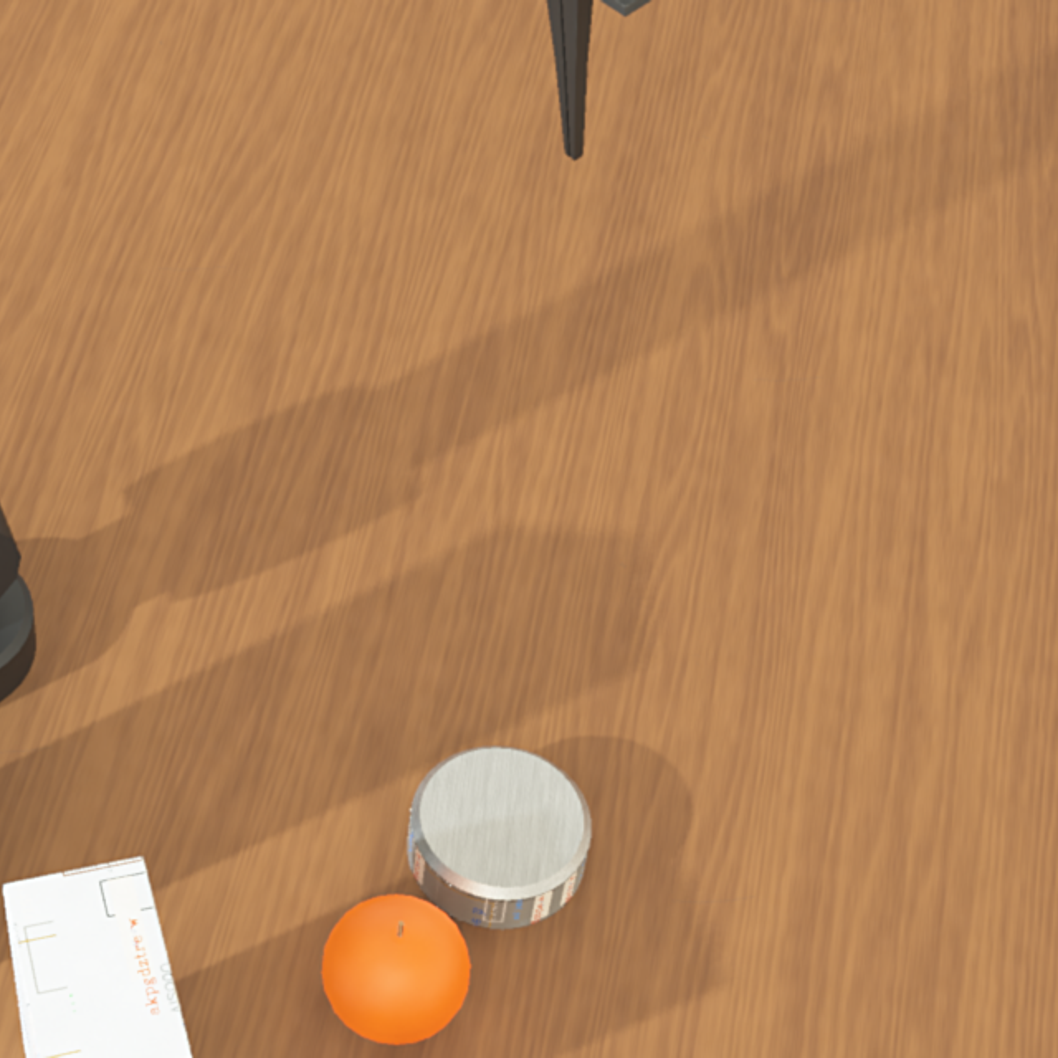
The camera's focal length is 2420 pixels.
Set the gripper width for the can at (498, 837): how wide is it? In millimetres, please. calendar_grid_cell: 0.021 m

83

